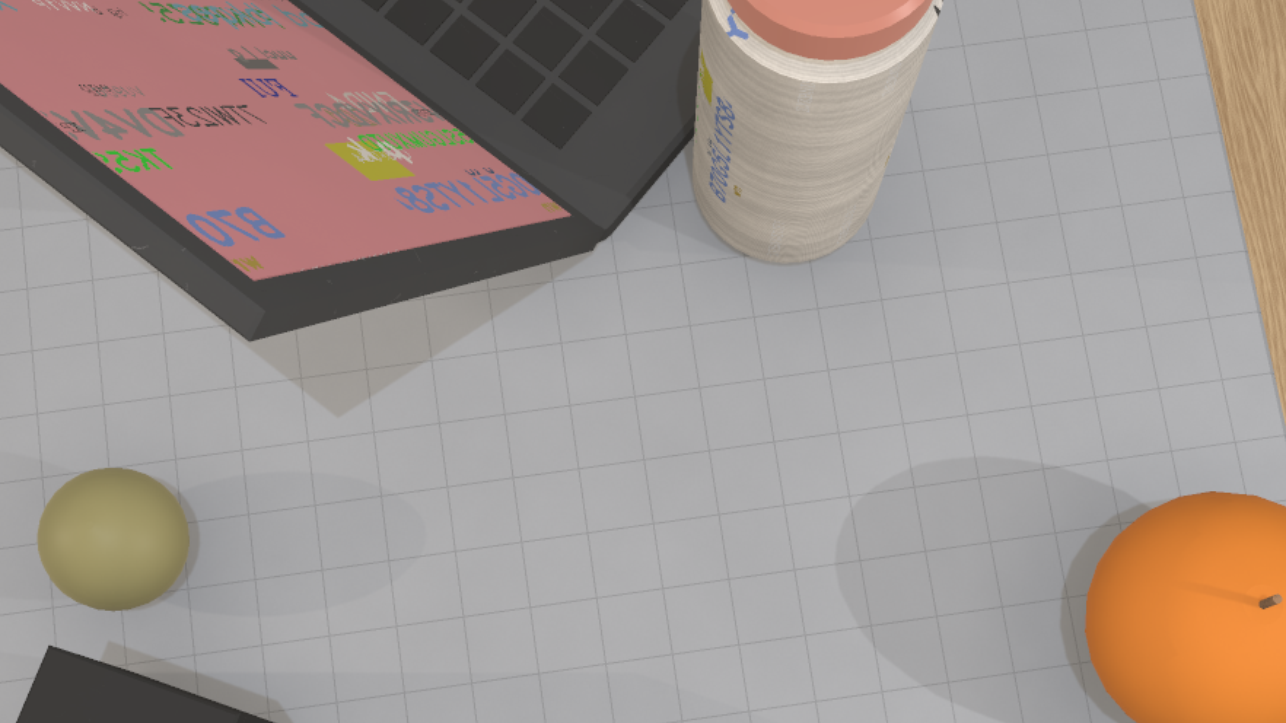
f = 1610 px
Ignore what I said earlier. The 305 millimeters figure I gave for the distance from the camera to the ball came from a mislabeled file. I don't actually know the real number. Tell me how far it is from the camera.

~461 millimeters

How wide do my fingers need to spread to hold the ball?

~41 millimeters

